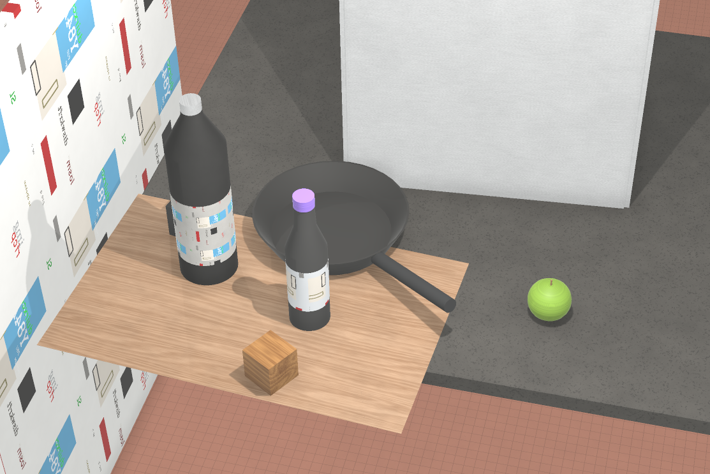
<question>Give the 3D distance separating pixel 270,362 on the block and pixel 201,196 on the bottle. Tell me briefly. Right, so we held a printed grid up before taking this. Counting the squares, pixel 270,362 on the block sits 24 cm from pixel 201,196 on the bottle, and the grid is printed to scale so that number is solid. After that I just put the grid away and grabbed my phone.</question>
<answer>According to the information above, 24 cm.</answer>
